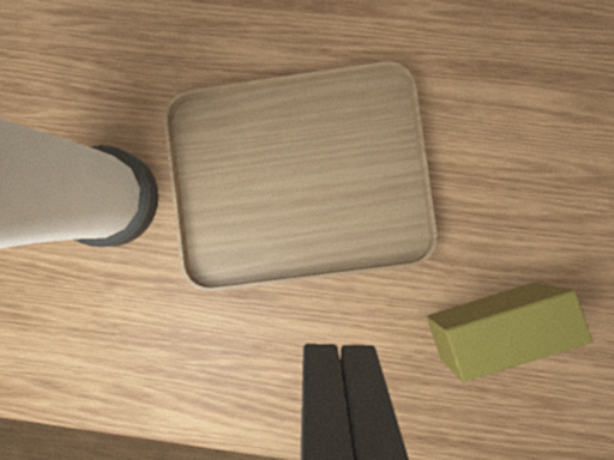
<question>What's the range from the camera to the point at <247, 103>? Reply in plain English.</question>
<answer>I'd estimate 348 mm.</answer>
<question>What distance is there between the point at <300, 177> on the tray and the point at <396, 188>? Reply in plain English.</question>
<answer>The distance is about 85 mm.</answer>
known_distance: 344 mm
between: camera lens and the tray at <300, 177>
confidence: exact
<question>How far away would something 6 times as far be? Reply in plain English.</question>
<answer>It works out to 2064 mm.</answer>
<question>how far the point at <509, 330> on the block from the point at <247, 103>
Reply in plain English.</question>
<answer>I get 282 mm.</answer>
